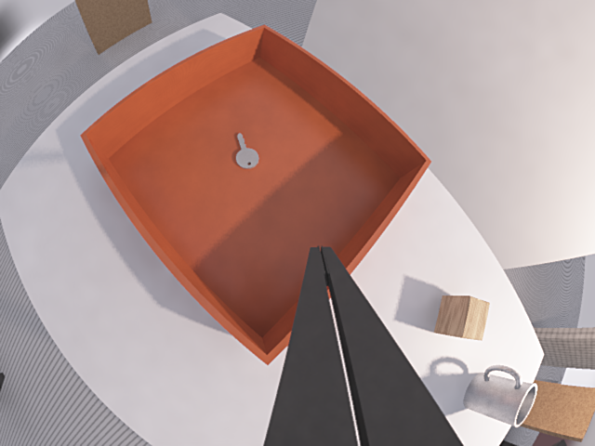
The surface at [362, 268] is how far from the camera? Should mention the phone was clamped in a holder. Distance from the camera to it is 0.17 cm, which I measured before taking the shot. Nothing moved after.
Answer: It looks closer to 26.2 cm, so I'd double-check that 0.17 cm.
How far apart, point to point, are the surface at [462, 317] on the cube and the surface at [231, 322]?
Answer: roughly 26.3 cm
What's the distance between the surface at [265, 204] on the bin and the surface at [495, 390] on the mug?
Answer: roughly 43.5 cm
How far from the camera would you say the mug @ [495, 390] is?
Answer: roughly 20.6 cm
